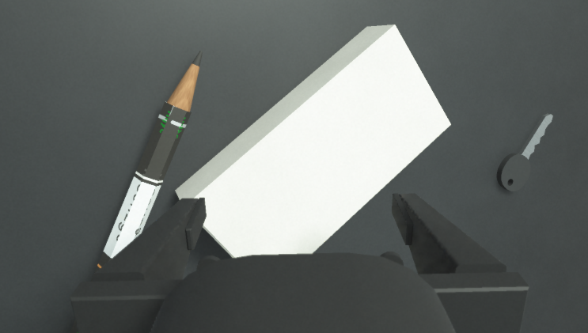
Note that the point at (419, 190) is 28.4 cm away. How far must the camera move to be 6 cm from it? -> 22.4 cm
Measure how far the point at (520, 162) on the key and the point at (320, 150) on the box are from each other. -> 15.9 cm
